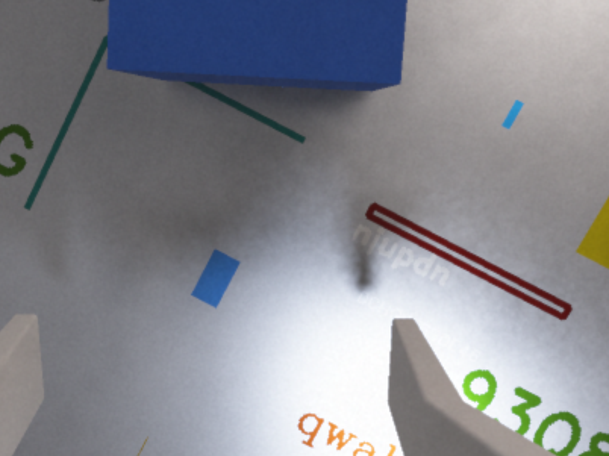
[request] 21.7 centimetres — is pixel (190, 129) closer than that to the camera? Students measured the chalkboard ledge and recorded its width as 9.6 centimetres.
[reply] yes
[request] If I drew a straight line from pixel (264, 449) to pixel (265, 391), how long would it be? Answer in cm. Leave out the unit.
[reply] 1.6
